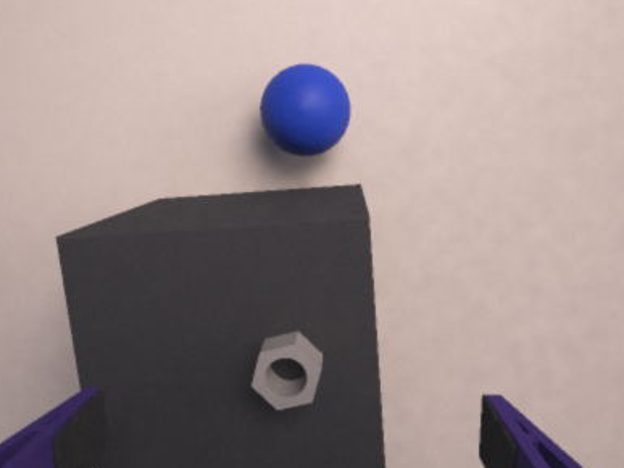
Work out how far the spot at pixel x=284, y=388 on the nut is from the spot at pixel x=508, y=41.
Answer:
180 millimeters
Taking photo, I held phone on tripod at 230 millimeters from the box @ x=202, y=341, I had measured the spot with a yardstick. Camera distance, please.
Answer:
230 millimeters
